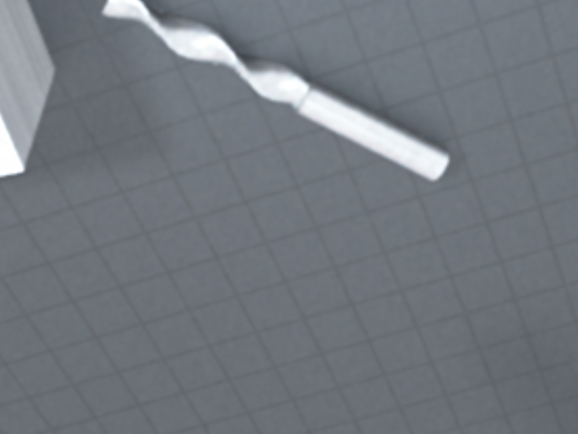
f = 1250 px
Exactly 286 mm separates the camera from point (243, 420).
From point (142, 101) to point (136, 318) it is 54 mm.
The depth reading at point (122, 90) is 235 mm.
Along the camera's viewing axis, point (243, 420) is 286 mm out.
